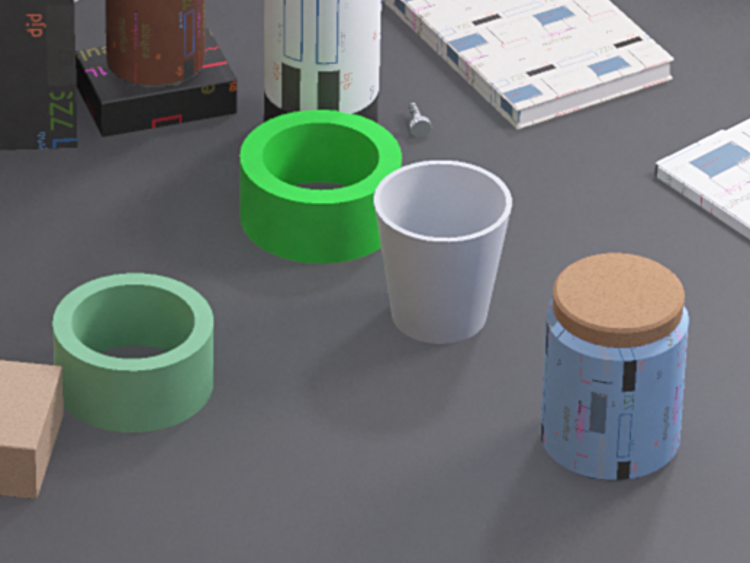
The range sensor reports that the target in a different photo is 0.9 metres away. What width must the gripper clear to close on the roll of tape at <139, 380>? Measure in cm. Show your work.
Distance from the camera ≈ 289.0 cm
Edges: (54, 353), (212, 353)
Span in the image = 212 - 54 = 158 px
Focal length ≈ 4740 px
Actual span = distance from the camera × span in the image / focal length = 289.0 × 158 / 4740 = 9.6 cm
